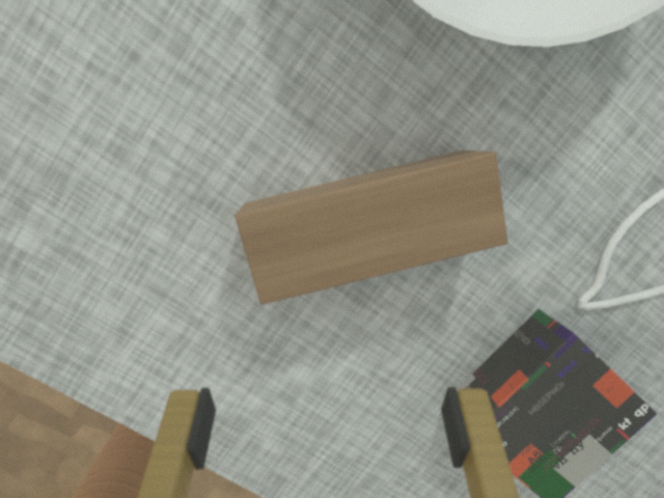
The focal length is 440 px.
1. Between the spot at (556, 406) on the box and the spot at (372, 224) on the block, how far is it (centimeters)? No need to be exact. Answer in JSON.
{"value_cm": 14}
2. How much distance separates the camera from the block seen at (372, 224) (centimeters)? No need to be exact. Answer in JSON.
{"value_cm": 19}
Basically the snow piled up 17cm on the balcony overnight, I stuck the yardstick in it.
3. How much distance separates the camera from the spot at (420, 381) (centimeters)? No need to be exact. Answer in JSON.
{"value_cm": 25}
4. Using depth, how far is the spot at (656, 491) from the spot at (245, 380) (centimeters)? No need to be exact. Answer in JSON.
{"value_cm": 28}
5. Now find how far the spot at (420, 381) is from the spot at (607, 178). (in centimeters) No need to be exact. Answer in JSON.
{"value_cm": 15}
